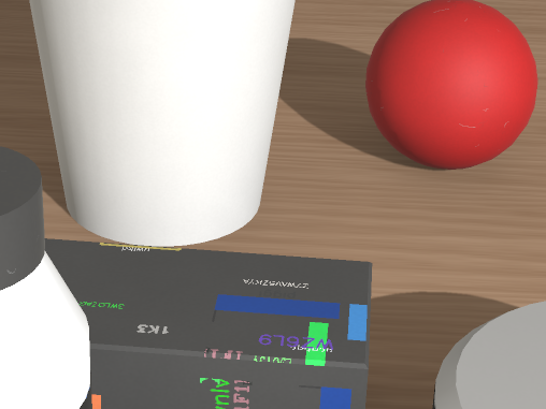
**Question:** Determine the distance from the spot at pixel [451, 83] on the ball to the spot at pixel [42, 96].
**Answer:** 160 mm.

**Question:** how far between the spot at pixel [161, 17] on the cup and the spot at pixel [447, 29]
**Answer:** 105 mm.

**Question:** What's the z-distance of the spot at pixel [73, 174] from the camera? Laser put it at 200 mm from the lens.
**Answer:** 200 mm.

